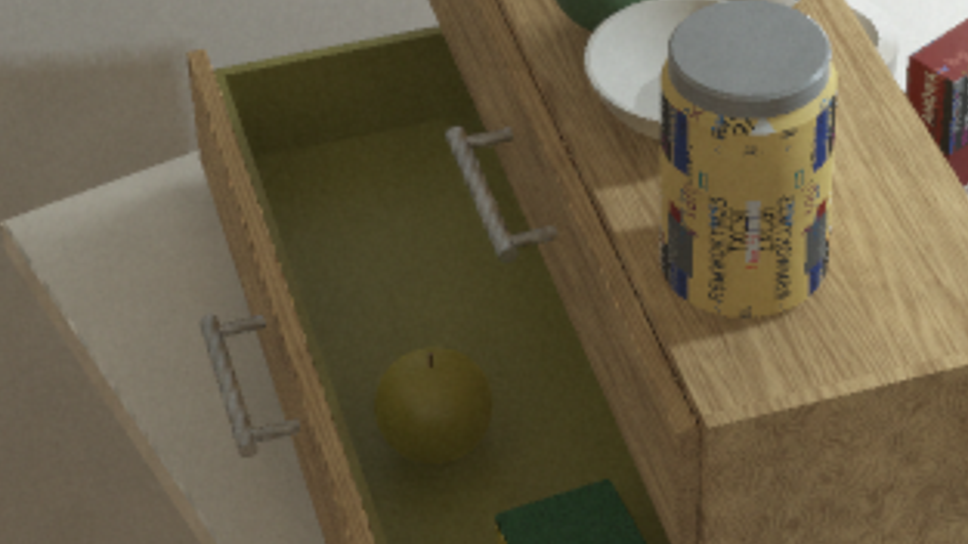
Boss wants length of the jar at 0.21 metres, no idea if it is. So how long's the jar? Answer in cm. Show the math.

Distance ≈ 143.7 cm
Opposite edges: (749, 1), (749, 316)
Size in the image = 316 - 1 = 315 px
Focal length ≈ 2910 px
True size = distance · size in the image / focal length = 143.7 · 315 / 2910 = 15.6 cm
